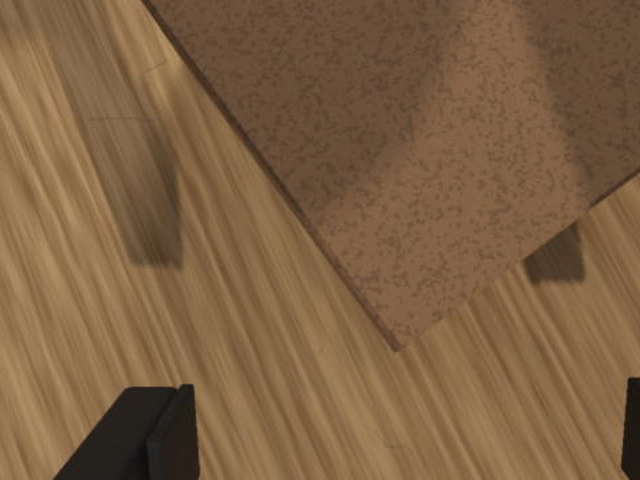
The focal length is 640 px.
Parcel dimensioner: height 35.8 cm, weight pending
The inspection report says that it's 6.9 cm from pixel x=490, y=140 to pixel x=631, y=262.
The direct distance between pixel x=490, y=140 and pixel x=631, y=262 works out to 6.9 cm.
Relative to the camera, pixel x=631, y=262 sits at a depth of 15 cm.
